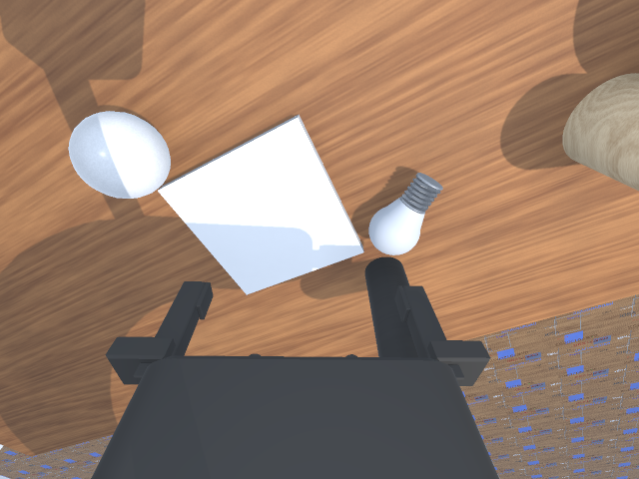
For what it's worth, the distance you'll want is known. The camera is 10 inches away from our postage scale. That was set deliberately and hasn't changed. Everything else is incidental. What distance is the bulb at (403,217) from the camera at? 6.4 inches
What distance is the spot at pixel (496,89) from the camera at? 5.8 inches
